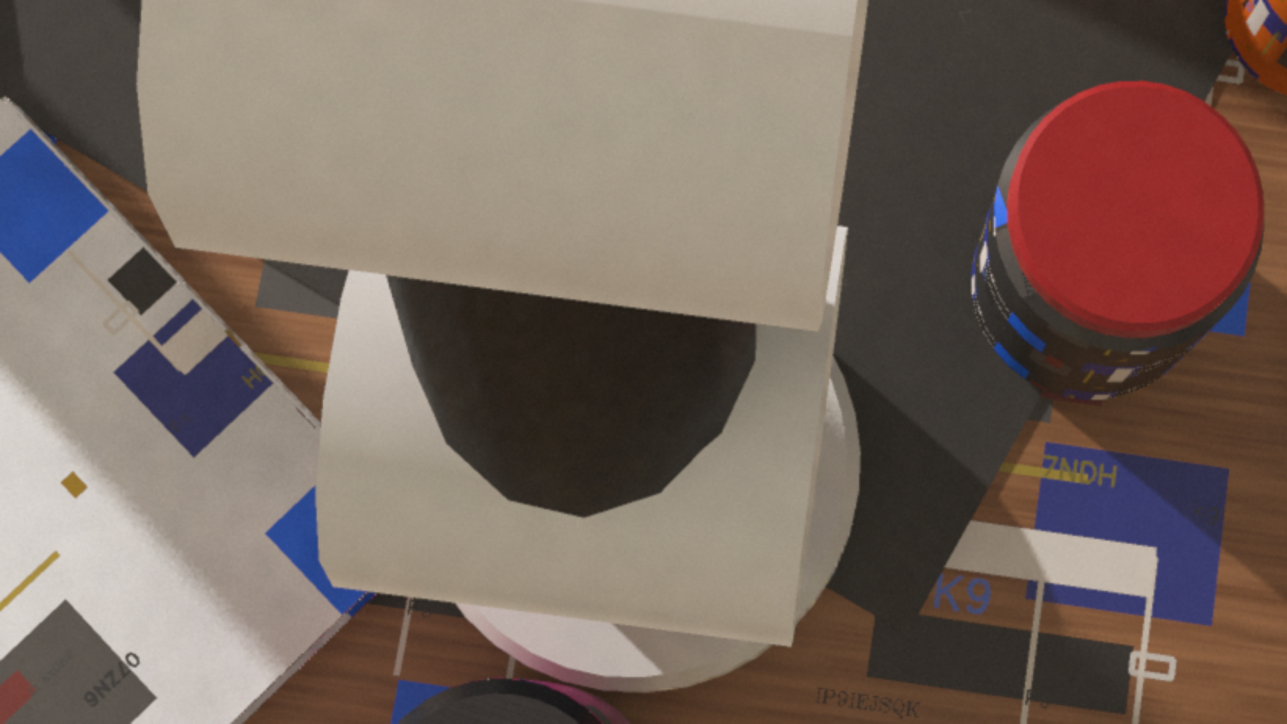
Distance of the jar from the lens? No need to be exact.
69 cm
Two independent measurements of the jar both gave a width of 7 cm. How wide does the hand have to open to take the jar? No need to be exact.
7 cm
